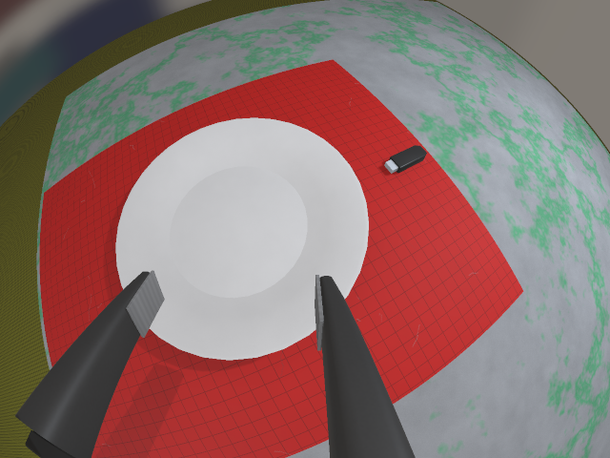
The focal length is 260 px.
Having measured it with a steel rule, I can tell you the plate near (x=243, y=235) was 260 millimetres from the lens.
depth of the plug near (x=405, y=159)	292 millimetres.
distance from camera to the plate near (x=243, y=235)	260 millimetres.
